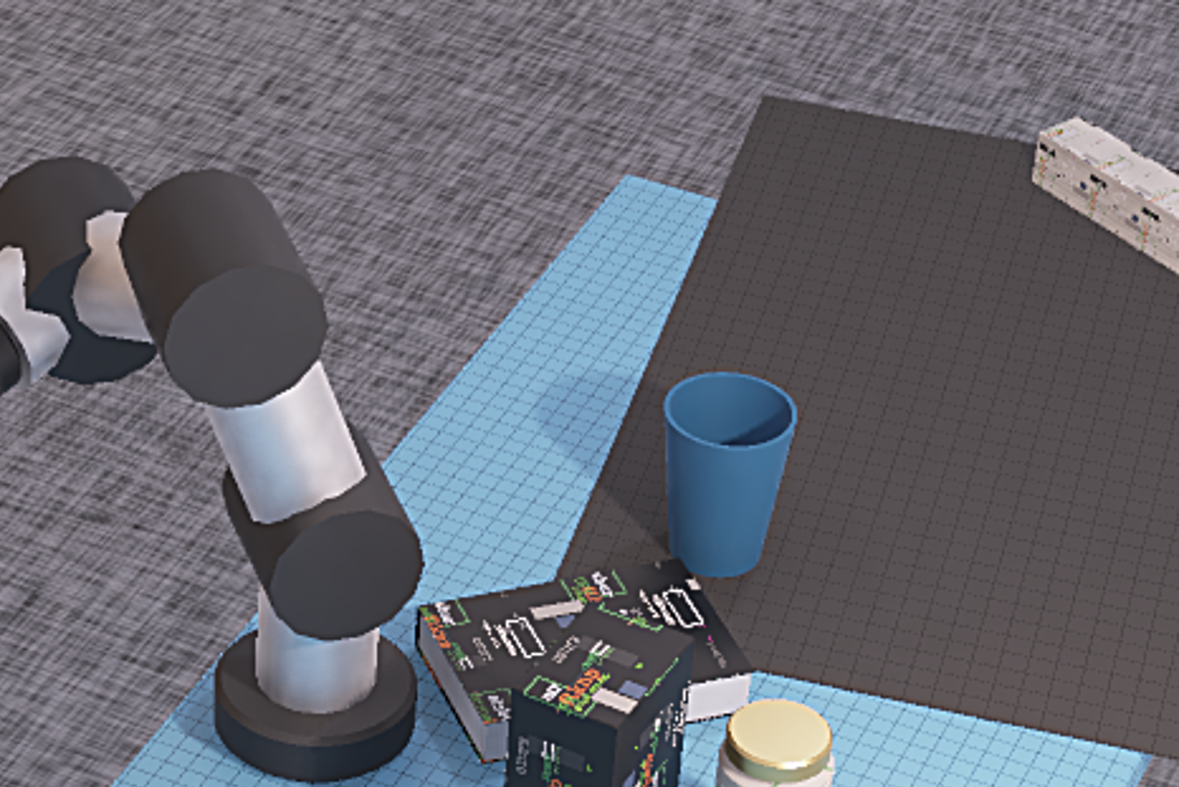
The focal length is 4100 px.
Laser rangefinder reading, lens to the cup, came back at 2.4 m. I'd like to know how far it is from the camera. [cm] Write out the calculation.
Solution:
Depth = 240.0 cm (given)
No estimate is needed, so the answer is 240.0 cm.
